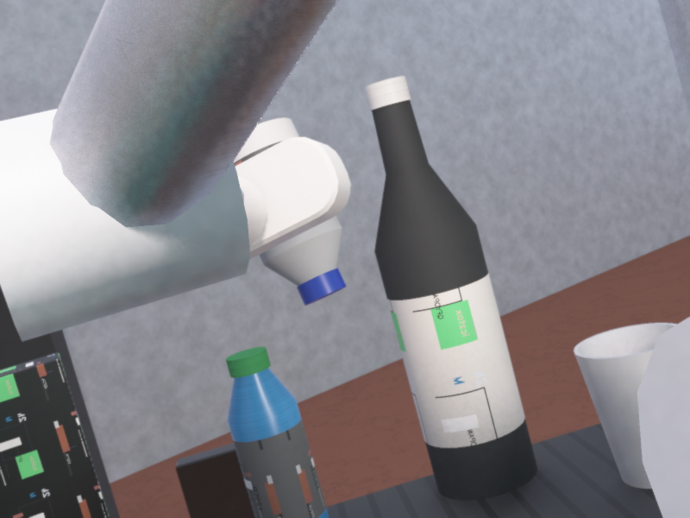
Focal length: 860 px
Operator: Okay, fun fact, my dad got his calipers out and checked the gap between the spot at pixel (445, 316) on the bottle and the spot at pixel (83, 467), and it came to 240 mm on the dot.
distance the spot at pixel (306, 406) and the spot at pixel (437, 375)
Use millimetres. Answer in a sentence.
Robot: It comes to 2542 millimetres.
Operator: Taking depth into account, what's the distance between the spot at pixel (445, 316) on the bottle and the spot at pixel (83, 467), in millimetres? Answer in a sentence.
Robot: I'll go with the given 240 millimetres.
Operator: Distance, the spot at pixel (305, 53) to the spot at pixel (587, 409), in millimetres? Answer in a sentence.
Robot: I get 1691 millimetres.
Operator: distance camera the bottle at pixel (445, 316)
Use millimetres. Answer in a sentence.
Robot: It's 534 millimetres away.
